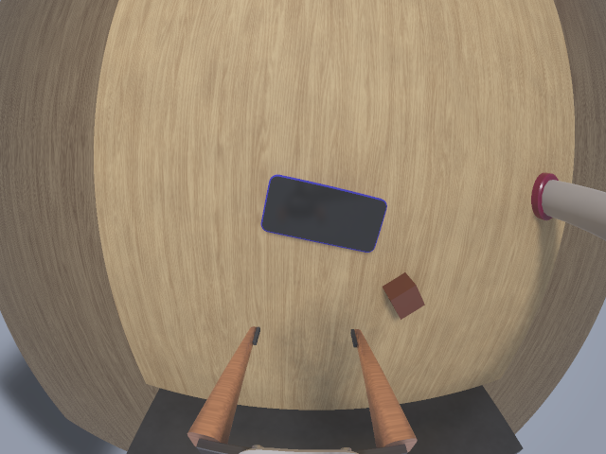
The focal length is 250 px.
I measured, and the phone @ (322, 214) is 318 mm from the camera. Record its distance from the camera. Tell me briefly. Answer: 318 mm.
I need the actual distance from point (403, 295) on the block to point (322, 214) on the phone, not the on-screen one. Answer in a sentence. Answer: I get 158 mm.
